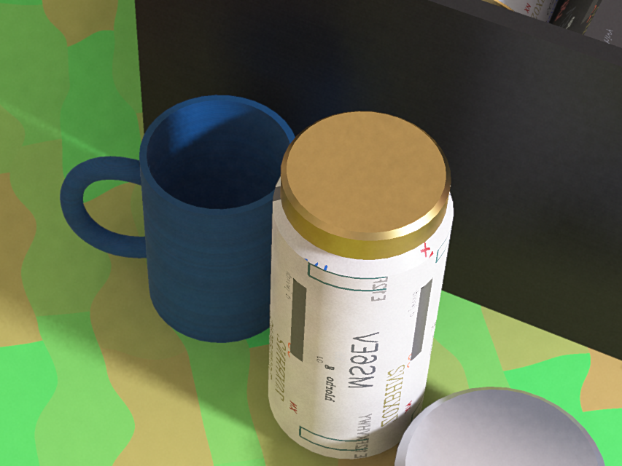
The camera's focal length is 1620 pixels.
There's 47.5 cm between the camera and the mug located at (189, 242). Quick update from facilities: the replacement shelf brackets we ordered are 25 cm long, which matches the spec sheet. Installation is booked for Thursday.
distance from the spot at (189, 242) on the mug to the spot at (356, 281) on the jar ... 7.8 cm
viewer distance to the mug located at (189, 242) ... 47.5 cm
